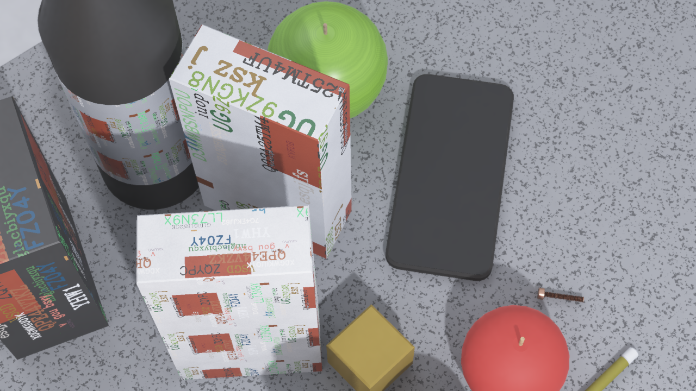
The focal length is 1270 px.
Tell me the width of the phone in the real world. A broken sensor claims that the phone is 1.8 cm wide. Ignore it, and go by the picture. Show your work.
Depth: about 86.0 cm
Edge pixels: (399, 169), (502, 184)
Size in pixels = sqrt((502 - 399)^2 + (184 - 169)^2) = 104 px
True size = depth * size in pixels / focal length = 86.0 * 104 / 1270 = 7.0 cm
